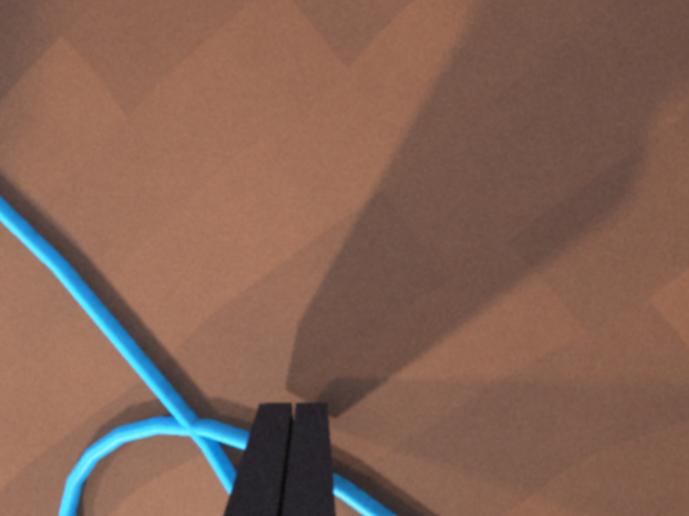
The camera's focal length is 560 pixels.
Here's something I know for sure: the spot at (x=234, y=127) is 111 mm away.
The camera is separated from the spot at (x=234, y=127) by 111 mm.
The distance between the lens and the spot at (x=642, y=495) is 103 mm.
